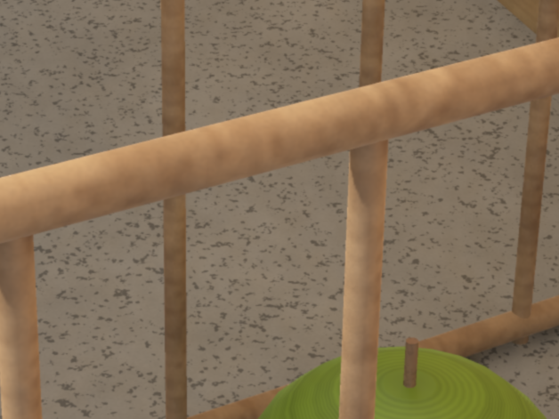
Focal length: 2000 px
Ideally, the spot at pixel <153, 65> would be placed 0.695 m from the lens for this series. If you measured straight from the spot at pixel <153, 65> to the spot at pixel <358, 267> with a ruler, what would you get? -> 0.409 m
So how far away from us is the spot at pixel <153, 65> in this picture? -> 0.674 m
